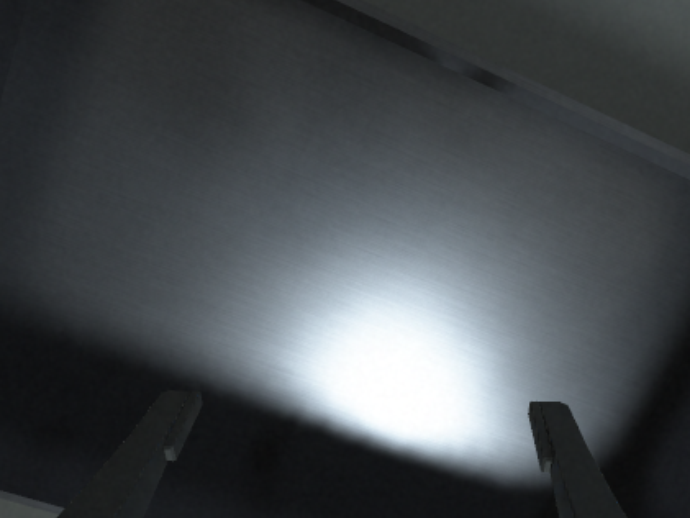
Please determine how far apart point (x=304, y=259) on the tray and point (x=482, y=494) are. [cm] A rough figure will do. 12
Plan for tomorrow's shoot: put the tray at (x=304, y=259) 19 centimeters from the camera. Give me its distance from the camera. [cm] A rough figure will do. 20
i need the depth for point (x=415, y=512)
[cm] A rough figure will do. 22
